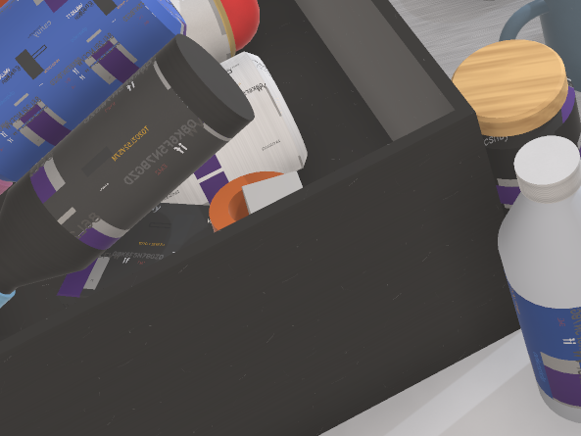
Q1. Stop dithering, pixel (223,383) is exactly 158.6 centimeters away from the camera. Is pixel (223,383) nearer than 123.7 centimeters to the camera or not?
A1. nope

